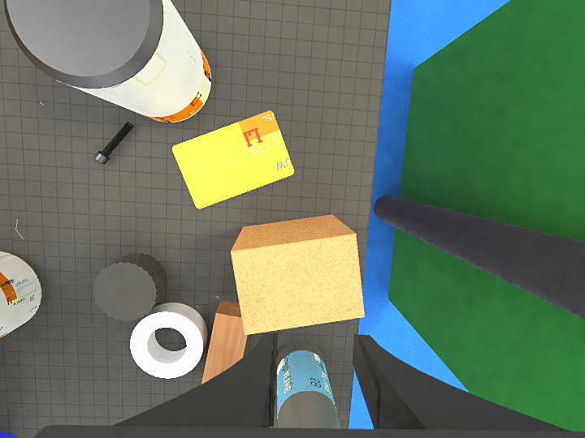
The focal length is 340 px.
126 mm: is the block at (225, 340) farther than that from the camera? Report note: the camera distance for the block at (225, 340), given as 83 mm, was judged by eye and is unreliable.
yes
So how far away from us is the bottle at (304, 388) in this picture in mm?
235 mm
